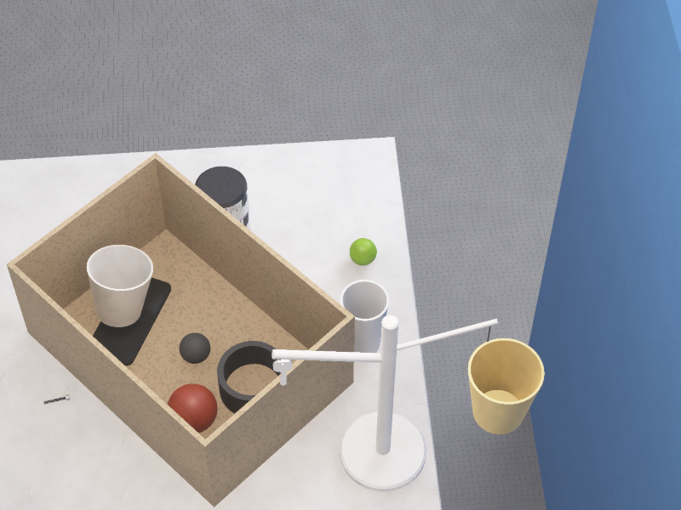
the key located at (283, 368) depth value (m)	1.81
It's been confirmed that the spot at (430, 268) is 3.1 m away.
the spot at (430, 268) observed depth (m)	3.1
